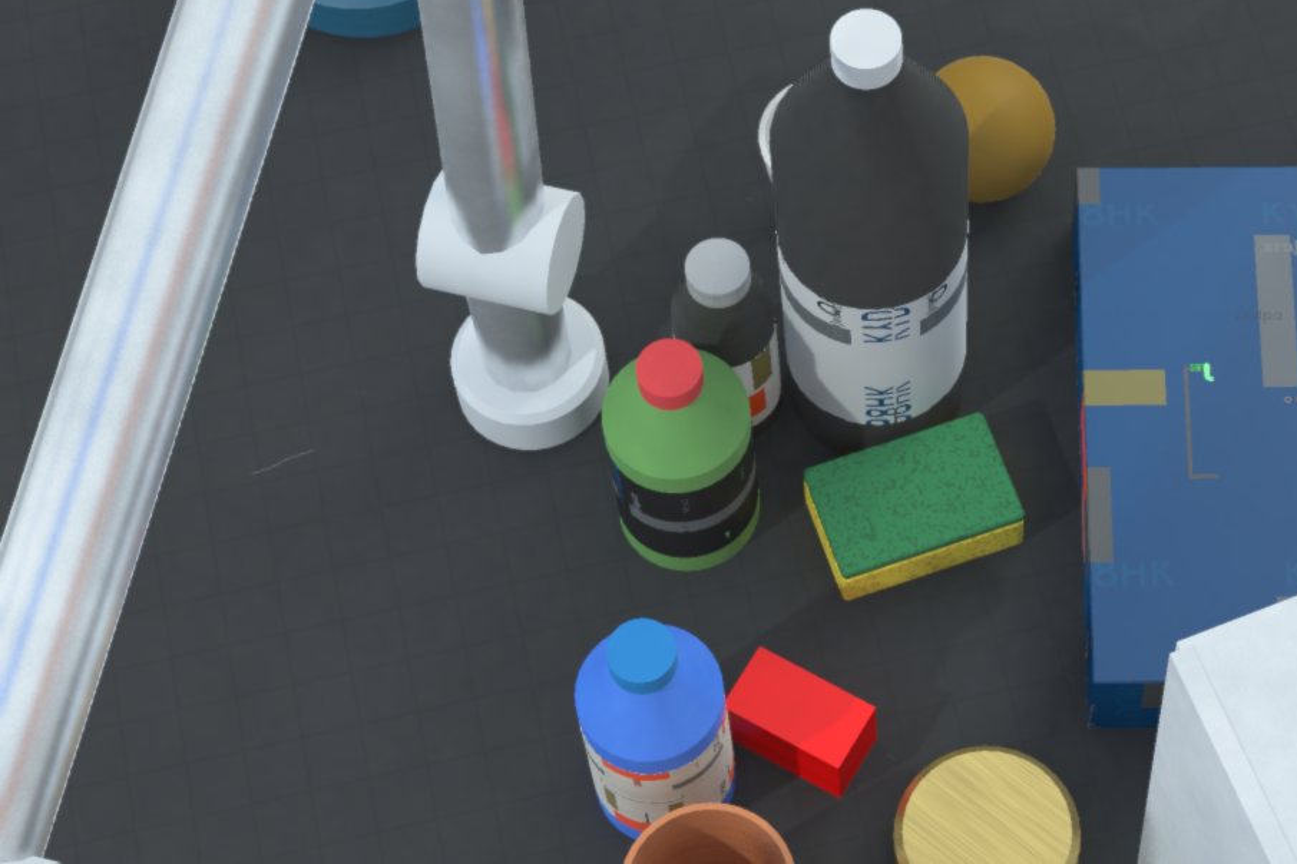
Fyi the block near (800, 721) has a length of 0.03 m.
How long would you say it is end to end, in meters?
0.03 m

